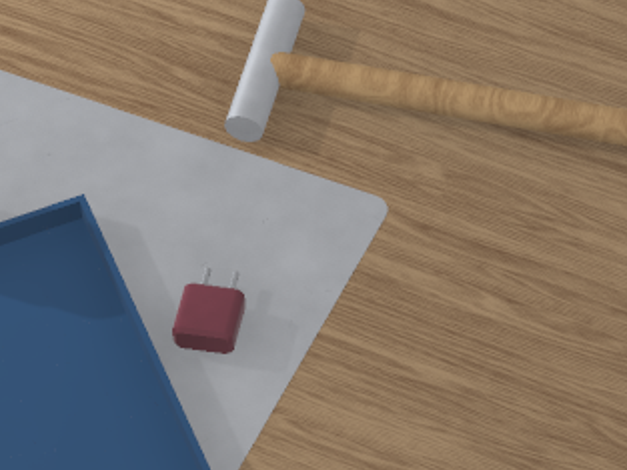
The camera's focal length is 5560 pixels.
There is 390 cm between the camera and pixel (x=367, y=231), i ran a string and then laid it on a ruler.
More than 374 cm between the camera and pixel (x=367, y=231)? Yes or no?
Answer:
Yes.
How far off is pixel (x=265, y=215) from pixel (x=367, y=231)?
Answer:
It comes to 7 cm.
